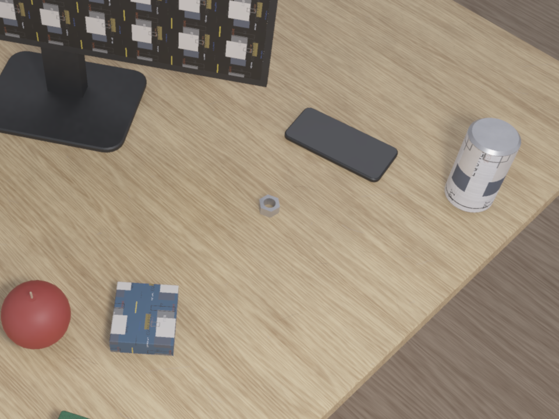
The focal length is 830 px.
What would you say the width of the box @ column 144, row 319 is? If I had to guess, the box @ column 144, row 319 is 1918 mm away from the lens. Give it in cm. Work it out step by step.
Distance ≈ 98.0 cm
Opposite edges: (113, 316), (176, 320)
Span in the image = √((176 − 113)² + (320 − 316)²) = 63 px
Physical span = distance × span in the image / focal length = 98.0 × 63 / 830 = 7.4 cm
